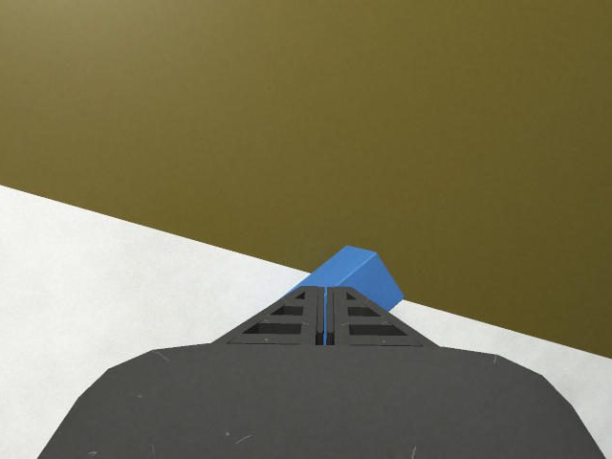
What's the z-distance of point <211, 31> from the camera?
approximately 7.5 inches
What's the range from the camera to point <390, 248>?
approximately 8.8 inches
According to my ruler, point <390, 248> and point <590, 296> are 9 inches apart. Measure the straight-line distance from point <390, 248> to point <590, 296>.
9 inches
